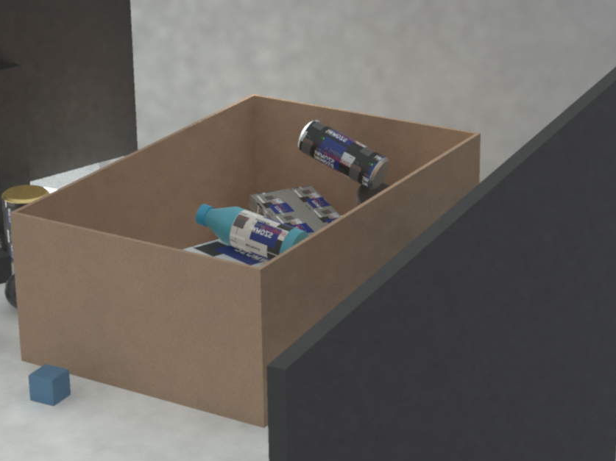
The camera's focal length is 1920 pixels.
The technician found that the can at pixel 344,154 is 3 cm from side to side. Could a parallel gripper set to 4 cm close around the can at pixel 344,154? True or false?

true

